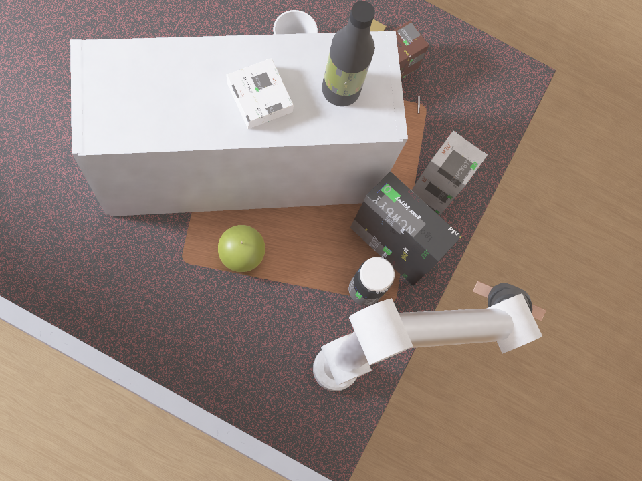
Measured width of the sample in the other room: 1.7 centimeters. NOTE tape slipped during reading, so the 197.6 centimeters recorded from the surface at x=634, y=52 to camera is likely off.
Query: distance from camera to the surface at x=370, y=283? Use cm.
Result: 139.5 centimeters
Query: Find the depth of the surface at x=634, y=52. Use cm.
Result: 261 centimeters
